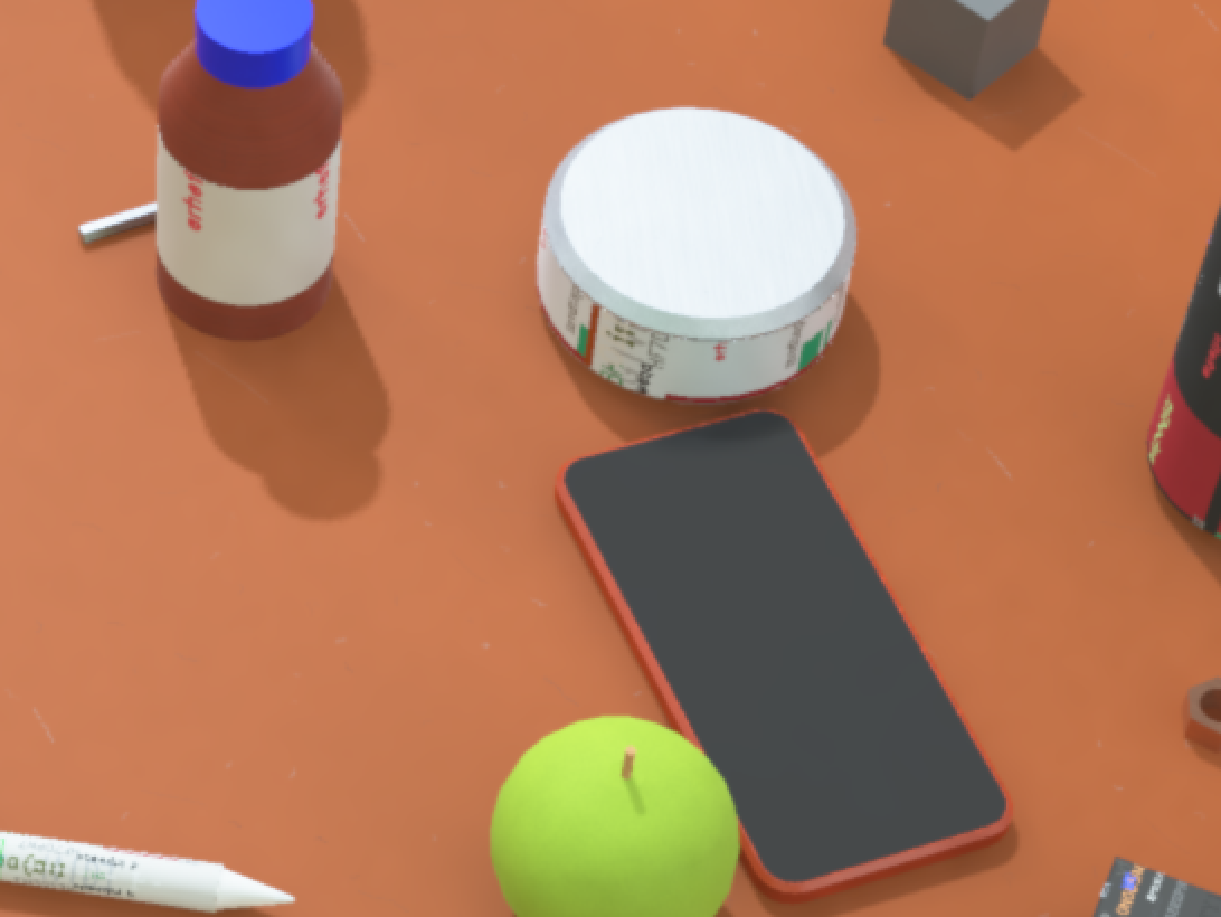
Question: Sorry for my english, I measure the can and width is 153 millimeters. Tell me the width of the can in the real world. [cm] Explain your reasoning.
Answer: True size: about 15.3 cm (from the question)
So the width is 15.3 cm.
